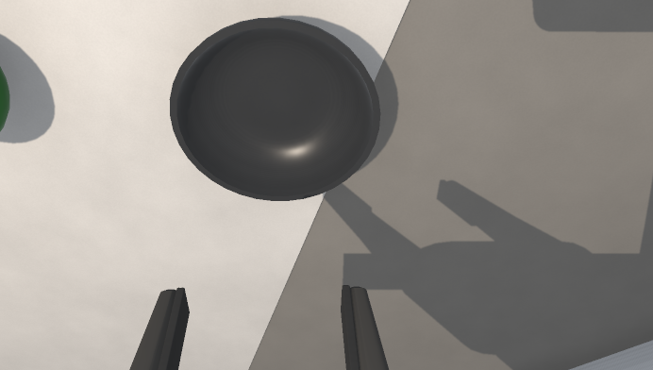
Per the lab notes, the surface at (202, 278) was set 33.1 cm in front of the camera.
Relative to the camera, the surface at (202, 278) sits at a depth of 33.1 cm.
